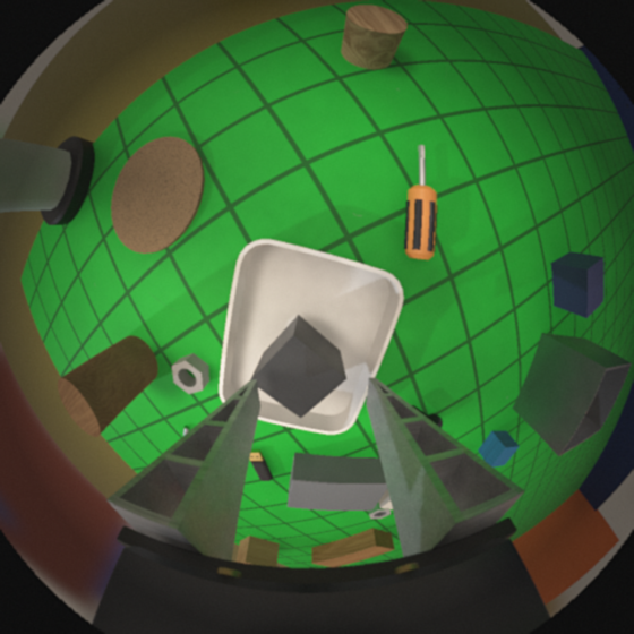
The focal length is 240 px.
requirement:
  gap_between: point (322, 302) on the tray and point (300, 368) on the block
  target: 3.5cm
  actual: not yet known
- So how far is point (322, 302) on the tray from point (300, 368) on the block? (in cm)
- 4.7cm
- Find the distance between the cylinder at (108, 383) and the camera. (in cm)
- 10.8cm
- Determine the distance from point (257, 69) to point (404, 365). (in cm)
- 25.1cm
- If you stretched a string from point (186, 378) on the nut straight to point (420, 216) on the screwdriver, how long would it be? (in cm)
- 19.7cm
